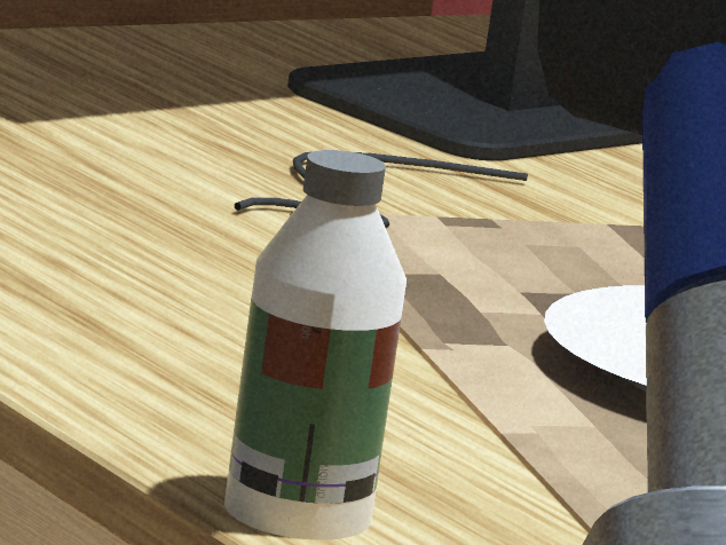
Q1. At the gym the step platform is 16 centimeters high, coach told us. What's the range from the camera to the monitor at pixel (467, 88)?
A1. 199.1 centimeters

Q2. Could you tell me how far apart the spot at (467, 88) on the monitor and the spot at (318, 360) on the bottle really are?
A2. 74.6 centimeters

